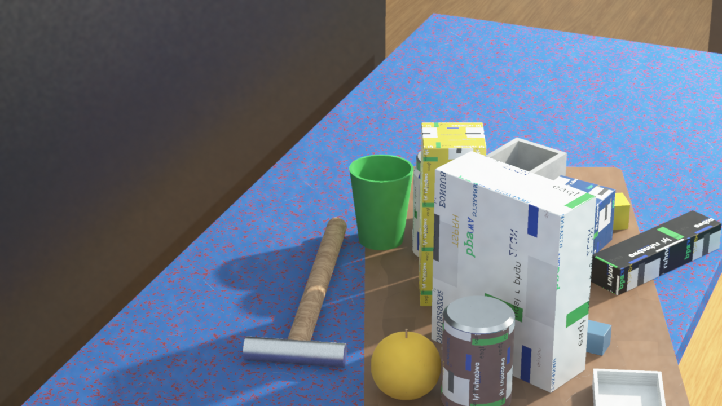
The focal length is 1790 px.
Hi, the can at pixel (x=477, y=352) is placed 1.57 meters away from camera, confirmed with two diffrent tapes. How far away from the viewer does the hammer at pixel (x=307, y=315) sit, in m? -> approximately 1.73 m
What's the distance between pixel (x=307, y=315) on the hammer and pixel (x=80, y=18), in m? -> approximately 0.37 m
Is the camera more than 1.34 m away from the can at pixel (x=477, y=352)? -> yes
